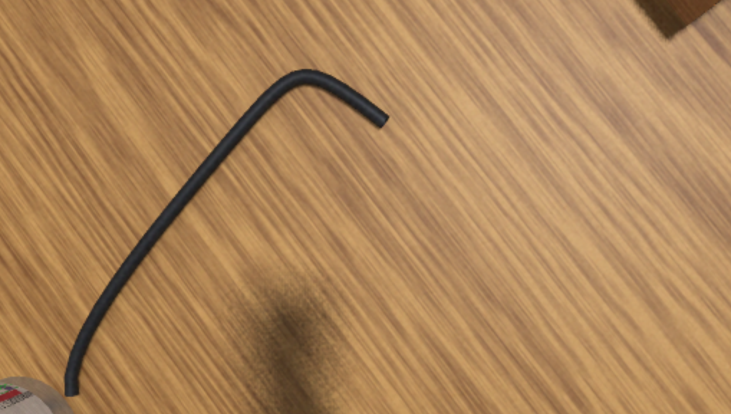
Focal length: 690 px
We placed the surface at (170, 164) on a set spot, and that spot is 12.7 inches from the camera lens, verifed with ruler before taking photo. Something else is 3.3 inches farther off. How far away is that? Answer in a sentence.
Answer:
That would be 16 inches.
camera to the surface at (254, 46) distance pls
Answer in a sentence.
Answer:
The surface at (254, 46) is at a depth of 12.5 inches.
